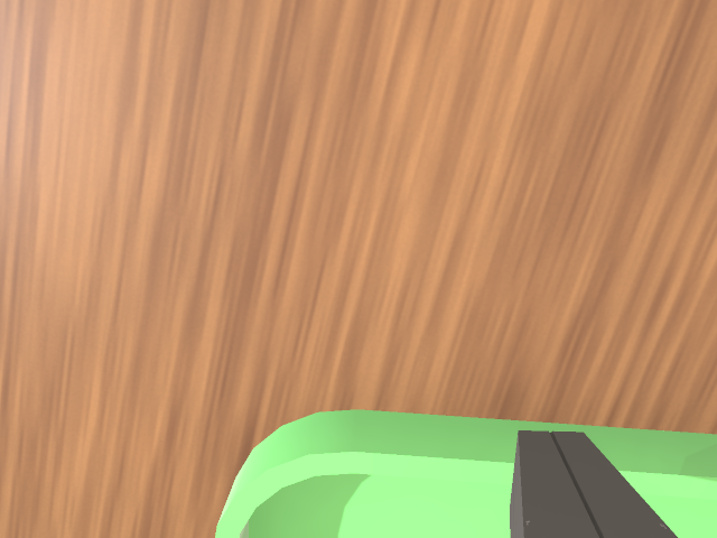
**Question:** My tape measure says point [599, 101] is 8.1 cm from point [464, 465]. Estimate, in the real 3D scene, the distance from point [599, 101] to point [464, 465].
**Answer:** 8.1 cm.

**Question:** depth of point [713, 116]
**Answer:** 12.5 cm.

